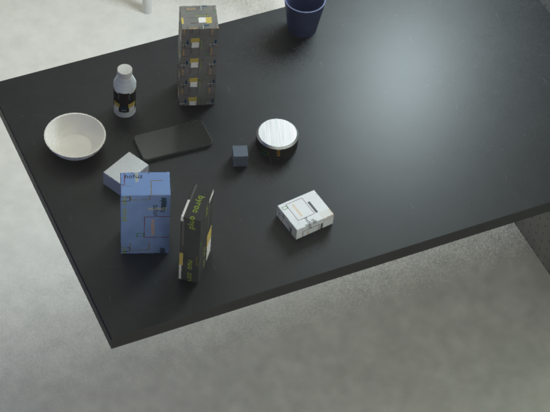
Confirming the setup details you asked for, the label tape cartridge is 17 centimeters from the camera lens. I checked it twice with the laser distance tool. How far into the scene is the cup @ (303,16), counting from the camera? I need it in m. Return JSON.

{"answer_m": 3.92}

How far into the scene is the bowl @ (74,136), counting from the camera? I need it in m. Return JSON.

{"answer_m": 3.74}

